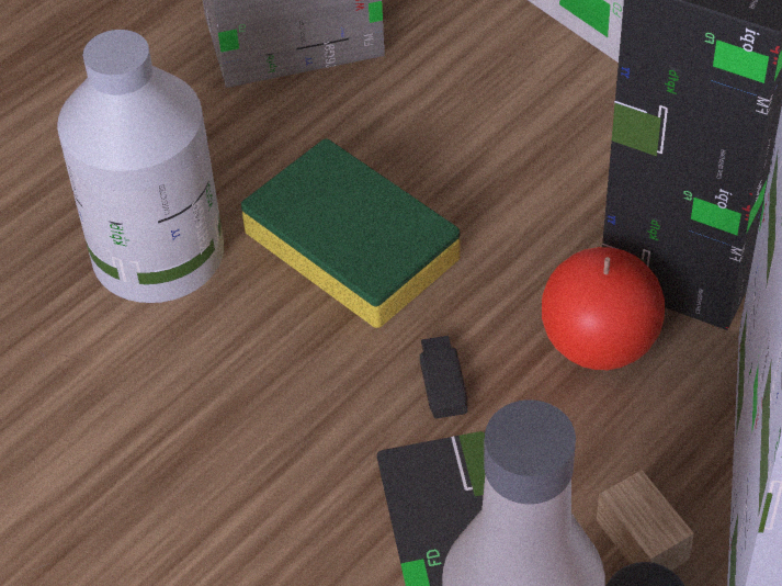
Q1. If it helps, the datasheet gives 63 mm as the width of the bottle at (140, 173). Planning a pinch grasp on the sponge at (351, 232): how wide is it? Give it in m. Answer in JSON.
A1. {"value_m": 0.064}

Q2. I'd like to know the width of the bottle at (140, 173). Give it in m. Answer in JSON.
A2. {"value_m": 0.063}

